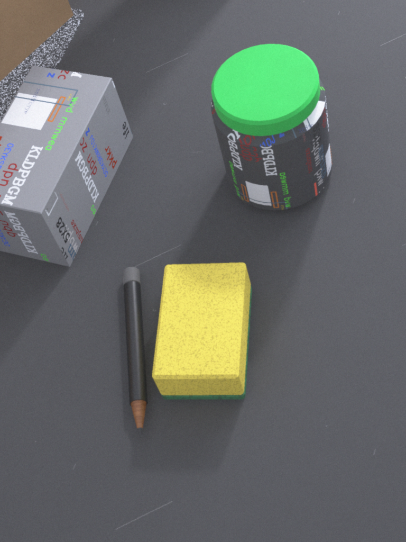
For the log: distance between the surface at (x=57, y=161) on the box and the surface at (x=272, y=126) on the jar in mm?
158 mm
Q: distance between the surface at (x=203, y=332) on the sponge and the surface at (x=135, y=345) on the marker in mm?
56 mm
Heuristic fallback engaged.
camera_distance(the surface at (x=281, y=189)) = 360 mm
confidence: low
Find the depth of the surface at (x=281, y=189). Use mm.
688 mm
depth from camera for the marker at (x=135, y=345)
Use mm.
662 mm
